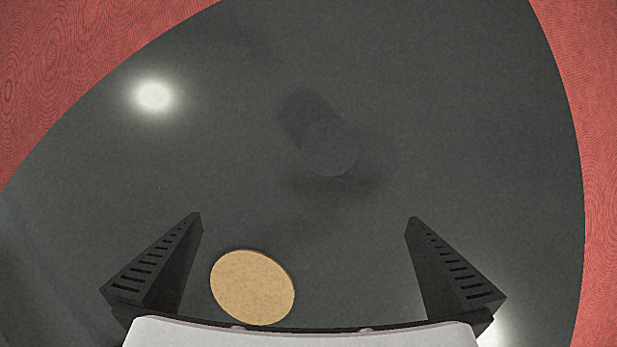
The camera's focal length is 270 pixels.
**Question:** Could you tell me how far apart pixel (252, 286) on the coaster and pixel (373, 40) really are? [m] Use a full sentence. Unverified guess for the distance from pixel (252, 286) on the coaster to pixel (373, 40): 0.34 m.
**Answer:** The distance from pixel (252, 286) on the coaster to pixel (373, 40) is 0.26 m.

